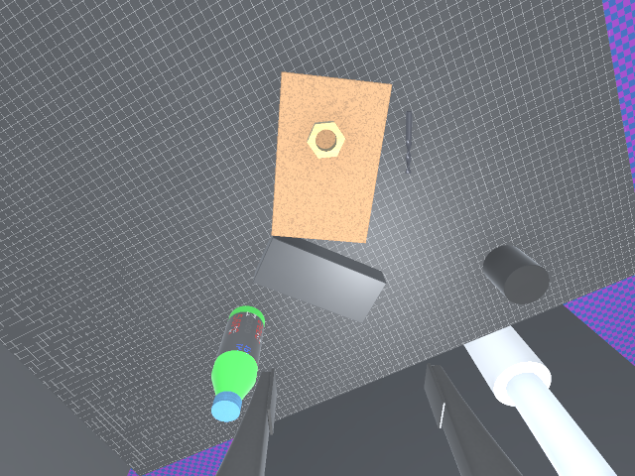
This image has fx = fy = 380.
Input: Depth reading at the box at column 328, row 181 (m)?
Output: 0.394 m
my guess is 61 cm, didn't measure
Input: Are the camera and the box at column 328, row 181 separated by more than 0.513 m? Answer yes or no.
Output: No
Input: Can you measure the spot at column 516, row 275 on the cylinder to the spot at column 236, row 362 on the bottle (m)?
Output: 0.351 m
